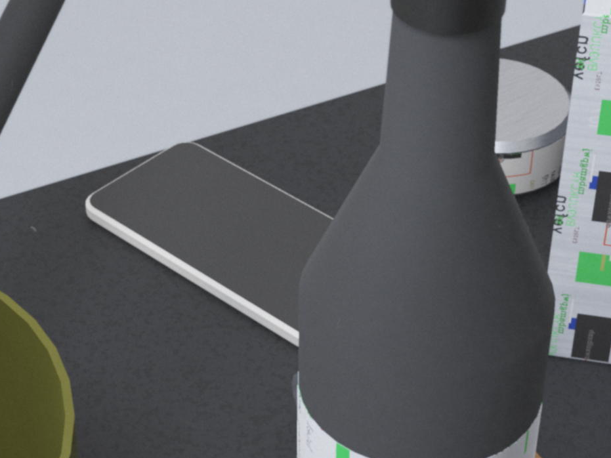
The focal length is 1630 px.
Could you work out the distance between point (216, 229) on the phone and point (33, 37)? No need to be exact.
6 inches
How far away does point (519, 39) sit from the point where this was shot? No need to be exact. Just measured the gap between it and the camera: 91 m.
Roughly 91 inches. The 91 m figure must have the wrong number or unit.
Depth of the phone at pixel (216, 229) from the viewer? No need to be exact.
31 inches
